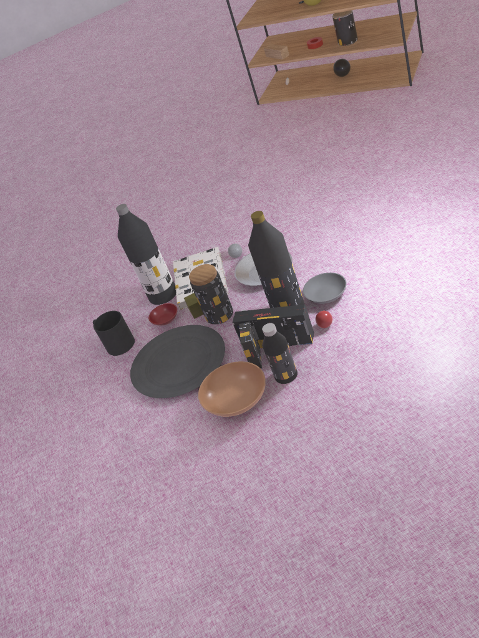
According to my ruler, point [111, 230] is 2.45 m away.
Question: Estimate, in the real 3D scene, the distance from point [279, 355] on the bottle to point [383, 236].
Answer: 0.57 m.

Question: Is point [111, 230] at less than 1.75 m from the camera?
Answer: No.

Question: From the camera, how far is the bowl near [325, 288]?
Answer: 1.88 m.

